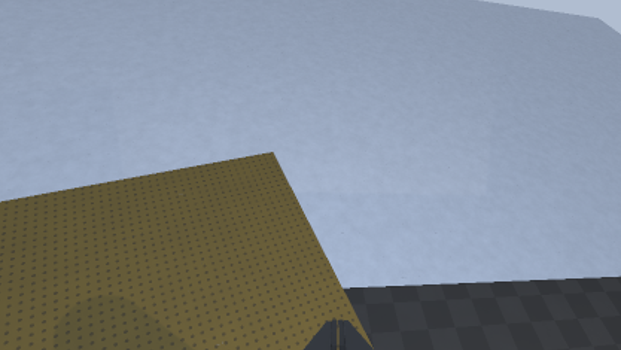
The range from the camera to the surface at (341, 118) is 94.8 inches.
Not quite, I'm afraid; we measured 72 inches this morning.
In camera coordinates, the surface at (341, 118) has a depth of 72 inches.
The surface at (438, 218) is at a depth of 56.2 inches.
